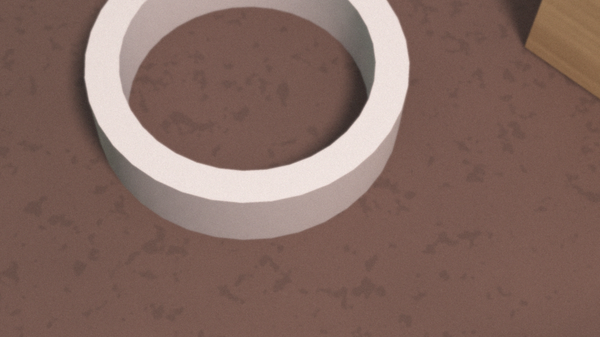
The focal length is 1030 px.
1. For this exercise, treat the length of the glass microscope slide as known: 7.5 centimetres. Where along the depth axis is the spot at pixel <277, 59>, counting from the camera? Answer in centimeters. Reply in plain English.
Maybe 33.4 centimetres.
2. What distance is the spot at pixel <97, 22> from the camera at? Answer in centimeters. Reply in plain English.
Close to 31 centimetres.
